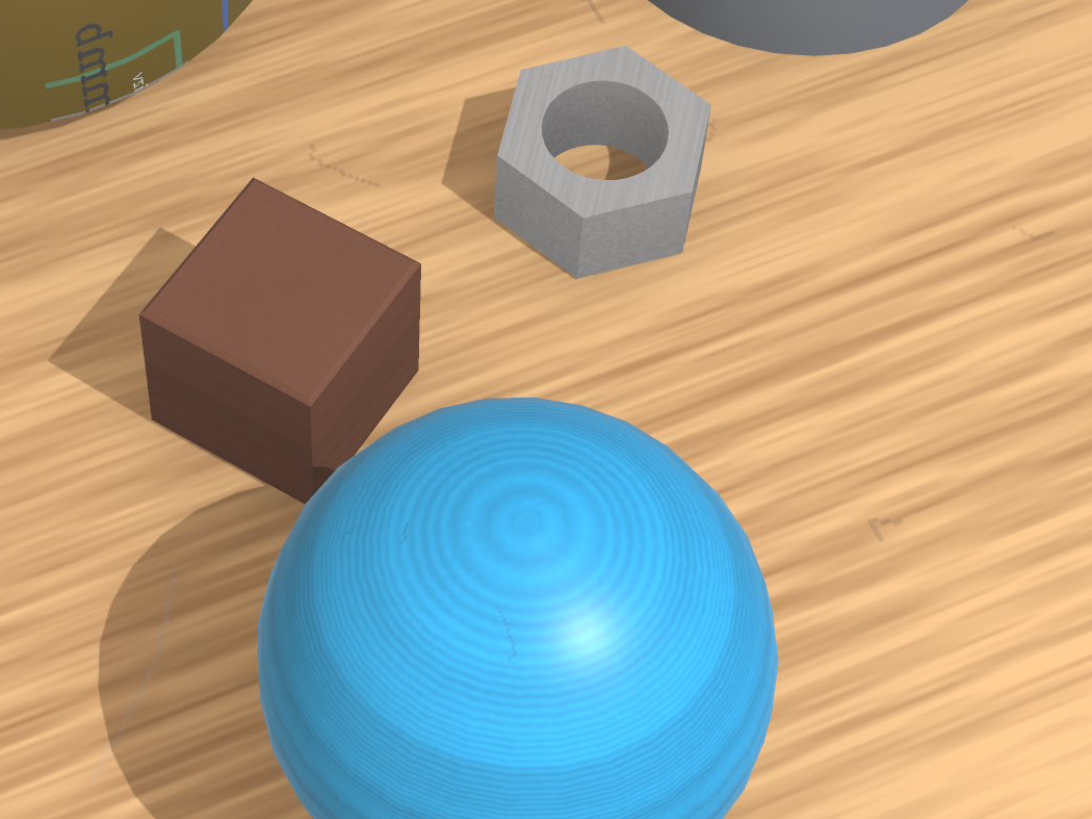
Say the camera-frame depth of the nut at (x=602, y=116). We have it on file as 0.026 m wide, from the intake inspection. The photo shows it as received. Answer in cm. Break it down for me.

Physical span = 2.6 cm (from the question)
Edges: (502, 140), (697, 183)
Span in the image = sqrt((697 - 502)^2 + (183 - 140)^2) = 200 px
Focal length: about 2780 px
Depth = focal length * physical span / span in the image = 2780 * 2.6 / 200 = 36.1 cm
